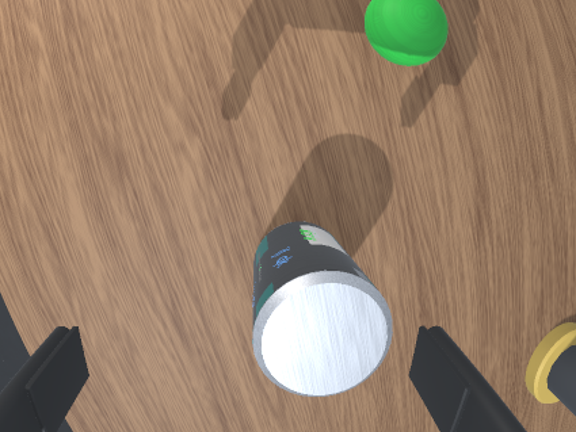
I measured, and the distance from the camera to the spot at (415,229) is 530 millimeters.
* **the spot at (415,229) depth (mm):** 530
